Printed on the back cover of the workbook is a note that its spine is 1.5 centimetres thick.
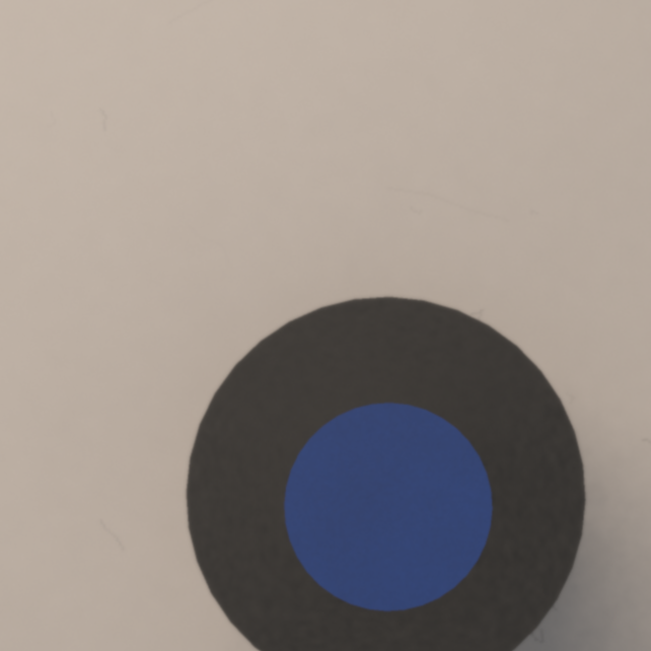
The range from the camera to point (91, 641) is 51.7 centimetres.
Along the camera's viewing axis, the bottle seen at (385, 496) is 33.7 centimetres out.
